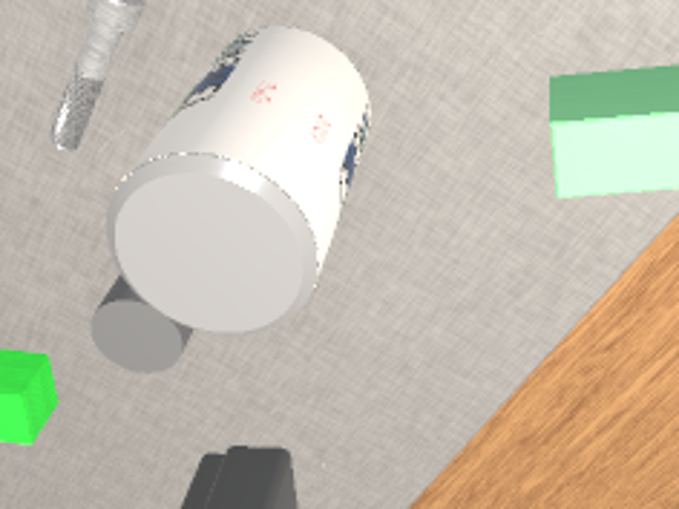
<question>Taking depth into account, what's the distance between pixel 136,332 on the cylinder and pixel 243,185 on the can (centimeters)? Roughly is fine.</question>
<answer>Around 17 centimetres.</answer>
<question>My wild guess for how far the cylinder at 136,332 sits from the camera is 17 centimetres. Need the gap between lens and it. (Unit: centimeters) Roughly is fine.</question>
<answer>About 43 centimetres from the camera.</answer>
